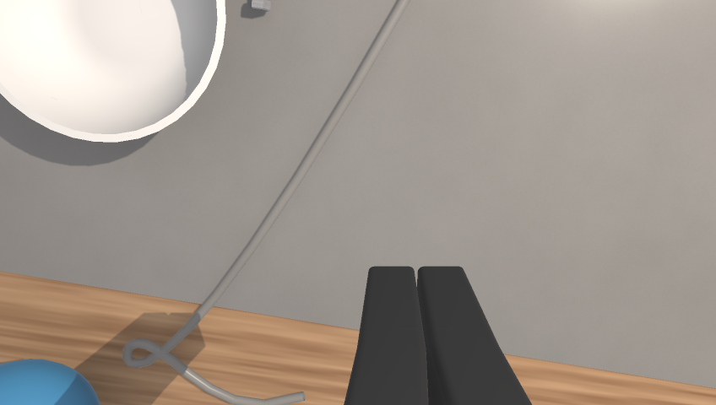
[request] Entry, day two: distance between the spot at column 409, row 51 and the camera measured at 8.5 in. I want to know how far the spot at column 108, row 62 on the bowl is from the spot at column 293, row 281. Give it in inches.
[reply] About 5.3 in
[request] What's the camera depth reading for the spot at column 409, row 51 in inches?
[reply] 8.5 in
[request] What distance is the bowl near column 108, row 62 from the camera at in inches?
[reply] About 8.4 in
